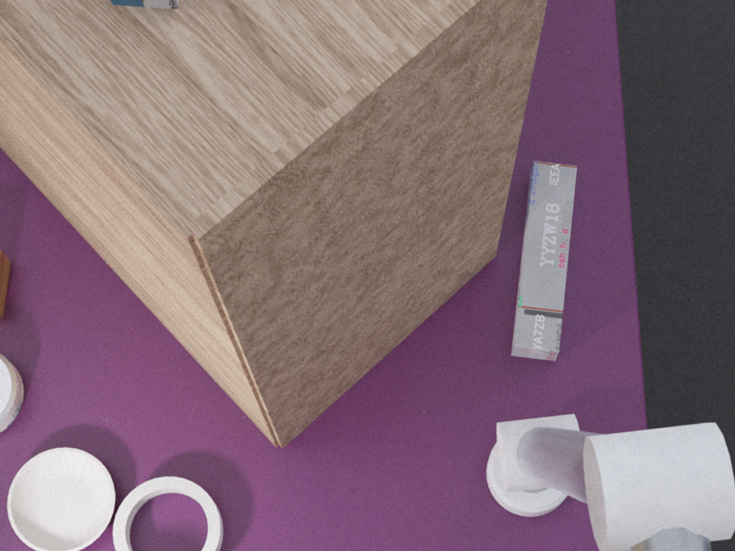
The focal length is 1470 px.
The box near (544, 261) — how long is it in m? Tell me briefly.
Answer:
0.19 meters end to end.
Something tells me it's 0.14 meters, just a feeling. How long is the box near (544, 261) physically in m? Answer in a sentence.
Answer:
I'd say 0.19 meters.
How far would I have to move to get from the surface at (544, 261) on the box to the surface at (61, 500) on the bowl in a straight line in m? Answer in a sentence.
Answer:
They're about 0.51 meters apart.
